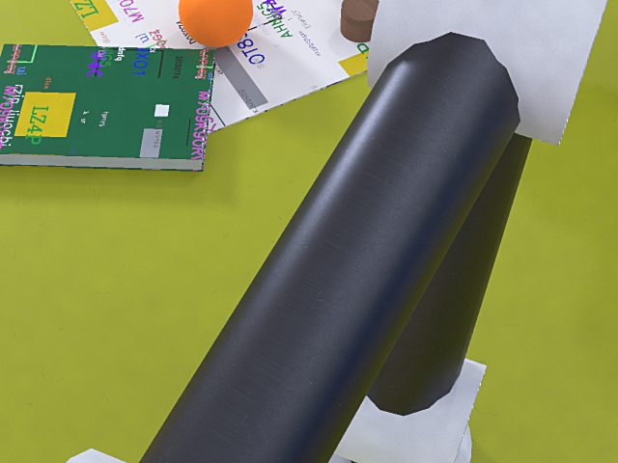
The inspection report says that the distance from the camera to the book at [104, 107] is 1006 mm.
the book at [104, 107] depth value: 1006 mm
